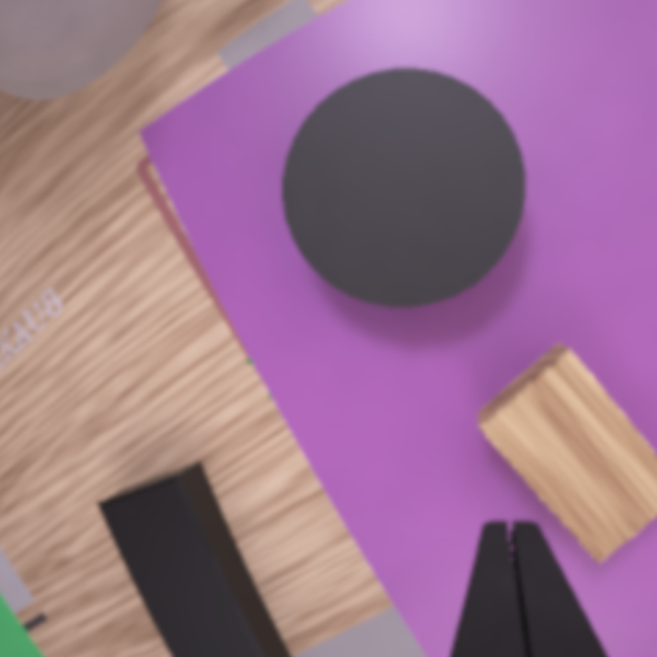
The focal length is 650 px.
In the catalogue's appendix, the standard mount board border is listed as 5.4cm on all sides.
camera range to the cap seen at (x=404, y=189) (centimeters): 15.2
